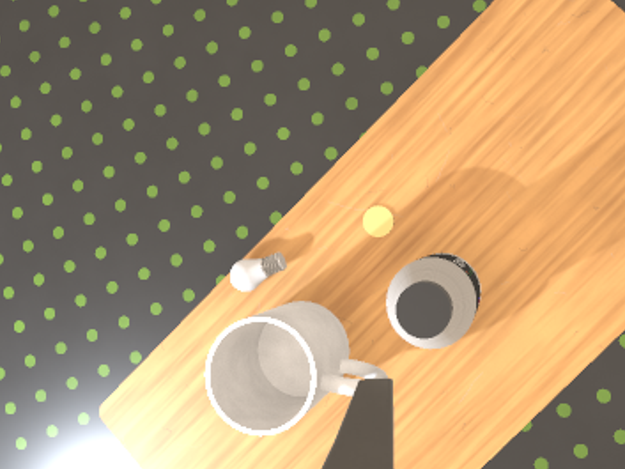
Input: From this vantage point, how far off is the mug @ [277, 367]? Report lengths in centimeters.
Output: 52.4 cm
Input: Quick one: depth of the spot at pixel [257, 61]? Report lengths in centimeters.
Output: 53 cm
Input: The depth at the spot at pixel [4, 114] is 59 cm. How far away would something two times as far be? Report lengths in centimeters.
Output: 118 cm
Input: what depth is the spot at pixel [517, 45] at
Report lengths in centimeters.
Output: 47.8 cm
